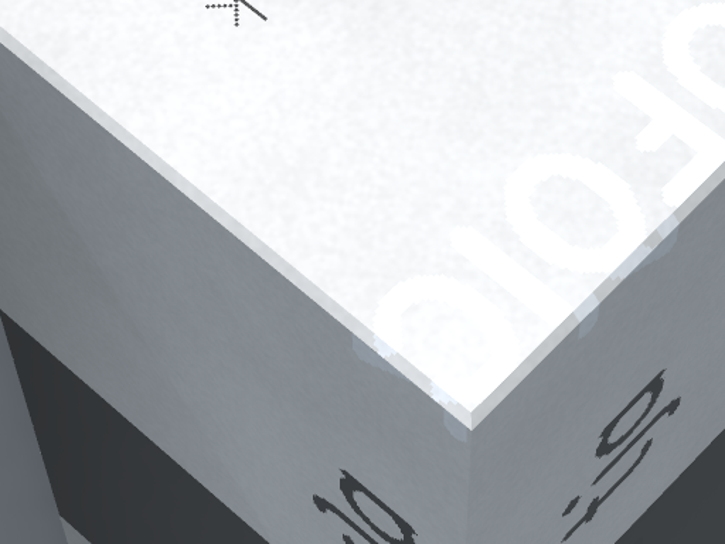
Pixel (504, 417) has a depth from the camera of 20.2cm.
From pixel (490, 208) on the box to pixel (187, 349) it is 4.1cm.
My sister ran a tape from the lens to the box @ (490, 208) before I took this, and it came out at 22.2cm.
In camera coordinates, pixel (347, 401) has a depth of 23.1cm.
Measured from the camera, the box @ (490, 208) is 22.2cm away.
